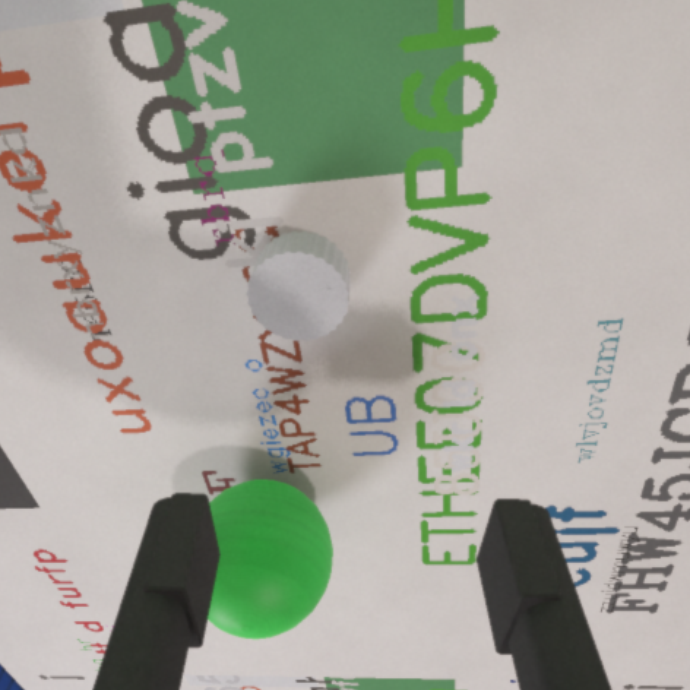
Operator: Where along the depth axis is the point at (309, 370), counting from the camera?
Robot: Roughly 0.196 metres.
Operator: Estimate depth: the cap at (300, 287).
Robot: Roughly 0.159 metres.
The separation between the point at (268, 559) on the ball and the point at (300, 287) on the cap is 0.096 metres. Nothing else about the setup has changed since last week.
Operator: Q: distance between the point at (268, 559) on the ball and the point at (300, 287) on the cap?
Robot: 0.096 metres.
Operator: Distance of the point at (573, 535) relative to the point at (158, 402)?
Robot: Roughly 0.187 metres.
